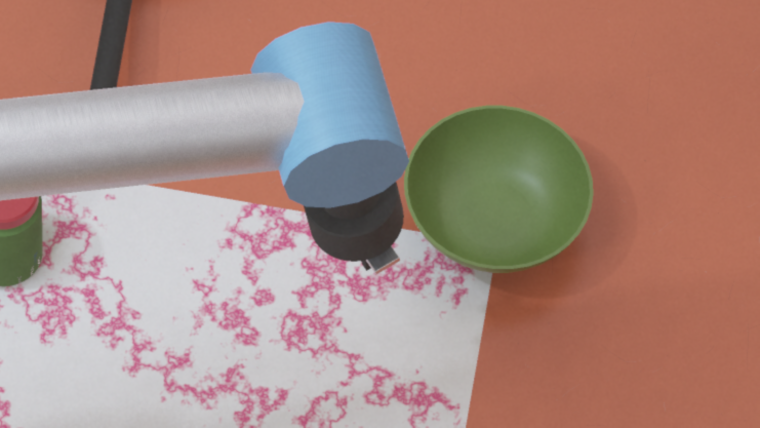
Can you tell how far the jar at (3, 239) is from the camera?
approximately 3.86 m

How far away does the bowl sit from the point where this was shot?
approximately 3.98 m

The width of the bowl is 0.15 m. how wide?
0.15 m

